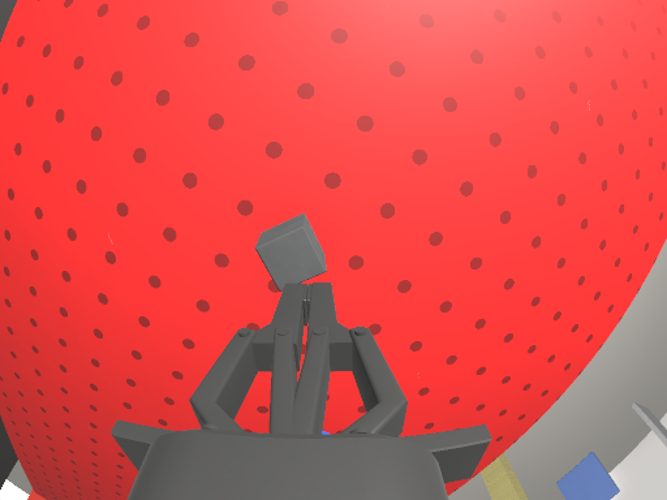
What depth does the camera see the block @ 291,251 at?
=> The camera is 227 mm from the block @ 291,251.
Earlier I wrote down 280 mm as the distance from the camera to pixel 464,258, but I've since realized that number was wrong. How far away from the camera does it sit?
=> 282 mm or so.
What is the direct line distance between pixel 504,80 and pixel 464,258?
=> The distance is about 166 mm.
